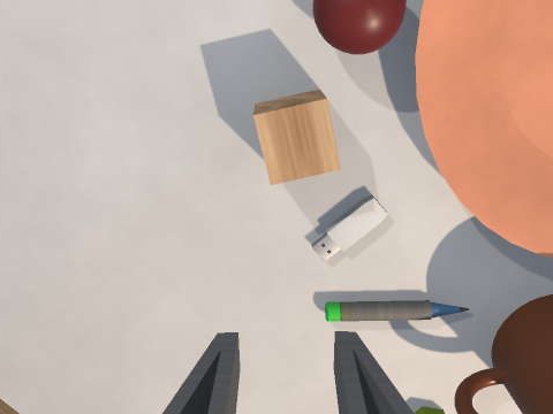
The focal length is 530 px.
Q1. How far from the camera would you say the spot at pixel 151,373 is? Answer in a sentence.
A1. The camera sees the spot at pixel 151,373 at a depth of 0.335 m.

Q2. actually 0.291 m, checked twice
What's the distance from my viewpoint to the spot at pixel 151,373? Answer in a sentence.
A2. The z-distance from the camera to the spot at pixel 151,373 is 0.291 m.

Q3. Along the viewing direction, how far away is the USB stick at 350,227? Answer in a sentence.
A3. The range from the camera to the USB stick at 350,227 is 0.257 m.

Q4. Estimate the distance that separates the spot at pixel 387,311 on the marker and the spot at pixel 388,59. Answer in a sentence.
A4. The 3D distance between the spot at pixel 387,311 on the marker and the spot at pixel 388,59 comes to 0.125 m.

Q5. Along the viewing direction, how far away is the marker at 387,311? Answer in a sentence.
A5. Along the camera's viewing axis, the marker at 387,311 is 0.27 m out.

